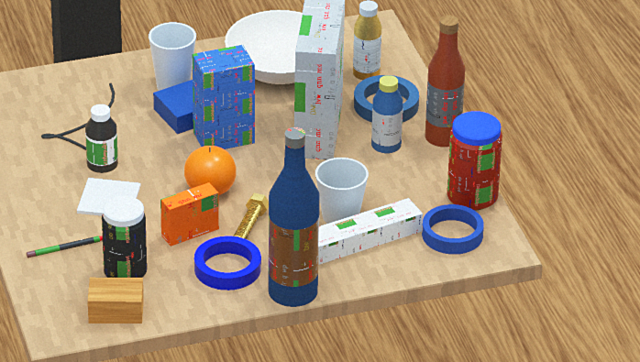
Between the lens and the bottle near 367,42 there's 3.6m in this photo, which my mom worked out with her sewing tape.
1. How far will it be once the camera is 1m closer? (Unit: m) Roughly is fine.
2.6m
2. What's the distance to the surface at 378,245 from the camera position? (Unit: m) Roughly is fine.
3.4m
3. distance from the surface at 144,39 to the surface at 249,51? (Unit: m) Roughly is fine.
1.3m
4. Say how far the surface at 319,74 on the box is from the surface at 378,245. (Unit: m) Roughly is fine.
0.2m
